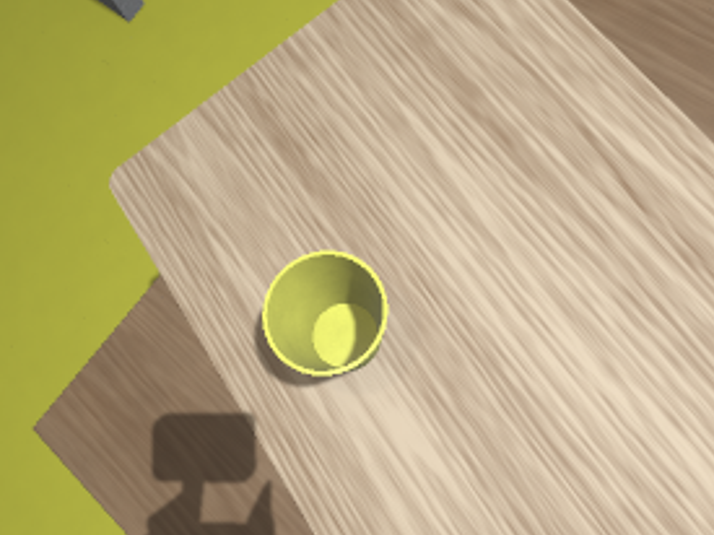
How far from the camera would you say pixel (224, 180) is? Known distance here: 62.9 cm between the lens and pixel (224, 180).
62.9 cm
